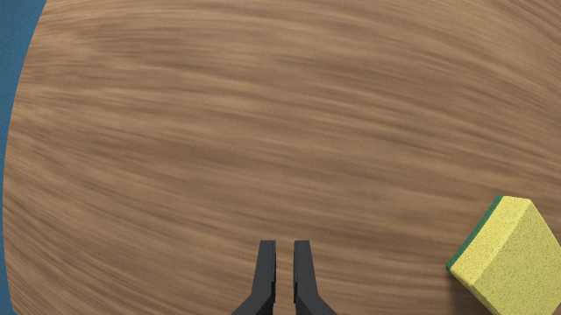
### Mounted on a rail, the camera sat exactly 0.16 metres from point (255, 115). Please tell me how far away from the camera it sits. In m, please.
0.16

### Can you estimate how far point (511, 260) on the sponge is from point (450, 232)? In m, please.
0.044

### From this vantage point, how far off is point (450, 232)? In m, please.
0.144

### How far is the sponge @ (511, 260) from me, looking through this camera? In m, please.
0.108

